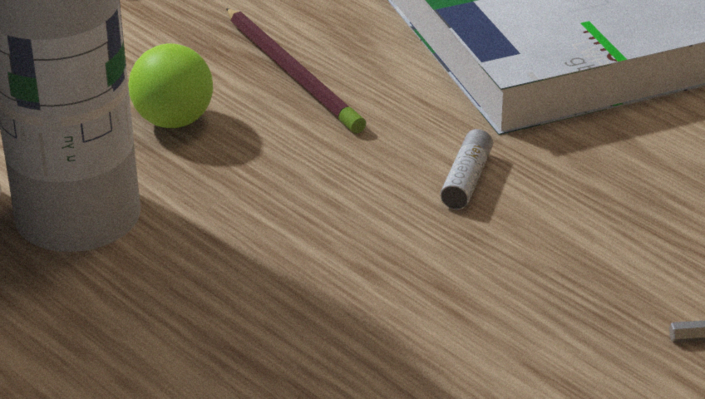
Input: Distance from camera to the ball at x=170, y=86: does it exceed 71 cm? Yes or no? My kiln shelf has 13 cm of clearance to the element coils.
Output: yes
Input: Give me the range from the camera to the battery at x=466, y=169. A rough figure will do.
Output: 84 cm
